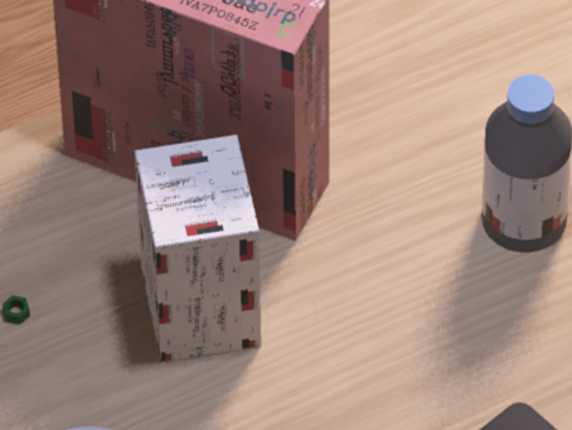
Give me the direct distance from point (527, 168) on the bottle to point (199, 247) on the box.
Around 0.23 m.
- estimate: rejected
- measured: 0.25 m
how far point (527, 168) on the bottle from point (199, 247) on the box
Based on your figure, 0.25 m.
